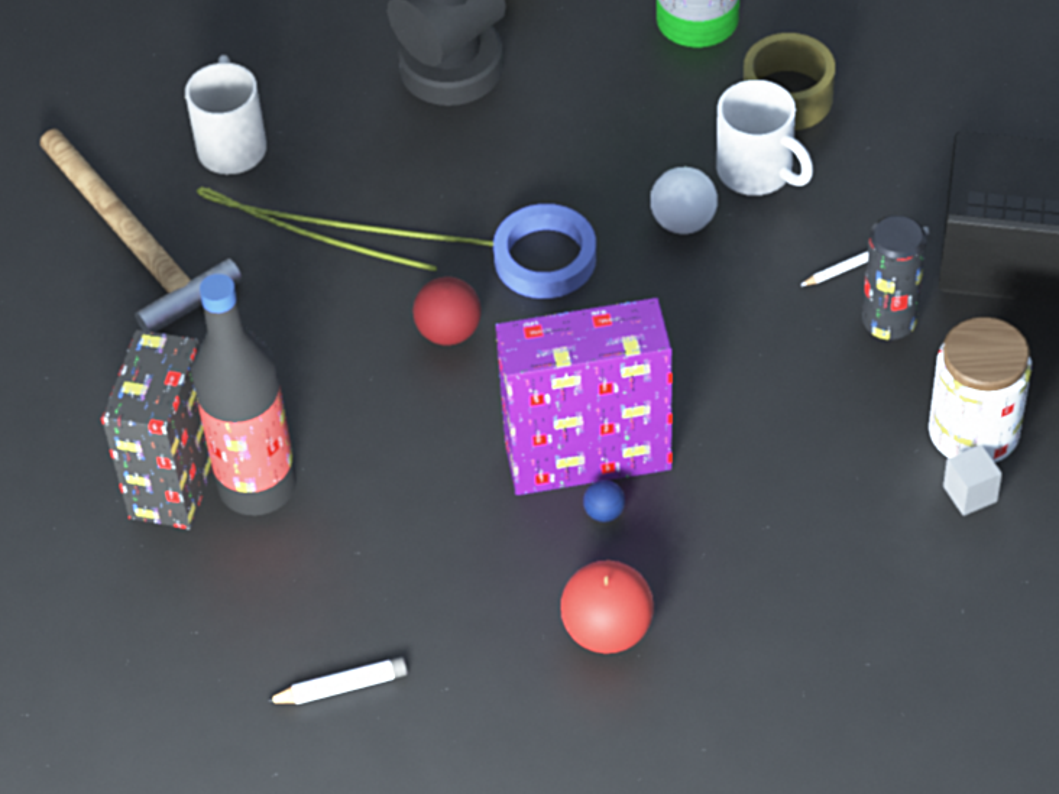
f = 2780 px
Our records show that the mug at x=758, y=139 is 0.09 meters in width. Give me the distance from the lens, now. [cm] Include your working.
Physical size ≈ 9.0 cm (as stated)
Edge pixels: (718, 146), (793, 128)
Size in pixels = sqrt((793 - 718)^2 + (146 - 128)^2) = 77 px
Depth = focal length * physical size / size in pixels = 2780 * 9.0 / 77 = 324.9 cm
